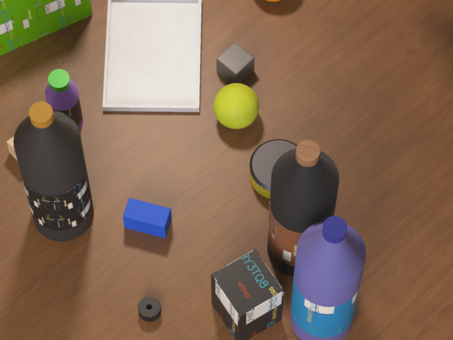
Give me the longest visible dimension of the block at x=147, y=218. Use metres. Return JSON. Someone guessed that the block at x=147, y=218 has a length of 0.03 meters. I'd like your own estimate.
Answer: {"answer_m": 0.07}
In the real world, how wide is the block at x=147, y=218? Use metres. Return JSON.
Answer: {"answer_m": 0.04}
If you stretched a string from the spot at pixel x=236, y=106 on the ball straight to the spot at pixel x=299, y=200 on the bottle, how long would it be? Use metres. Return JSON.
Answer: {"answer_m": 0.3}
